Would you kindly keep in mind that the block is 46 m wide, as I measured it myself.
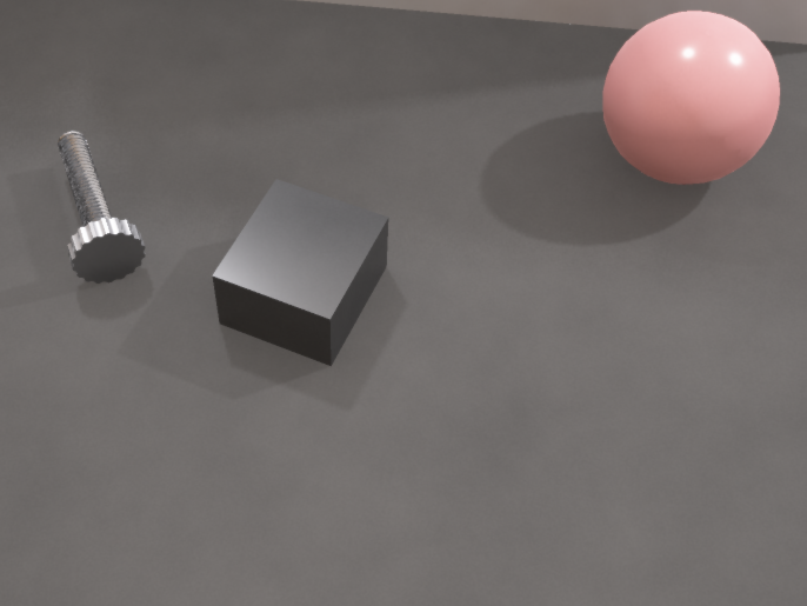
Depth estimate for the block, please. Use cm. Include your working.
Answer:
46 m can't be right, so I'll go by the picture.
Real size ~ 4.6 cm
Endpoints: (233, 243), (369, 295)
Size in pixels = sqrt((369 - 233)**2 + (295 - 243)**2) = 146 px
Focal length ~ 1200 px
Distance from the camera = focal length * real size / size in pixels = 1200 * 4.6 / 146 = 37.8 cm
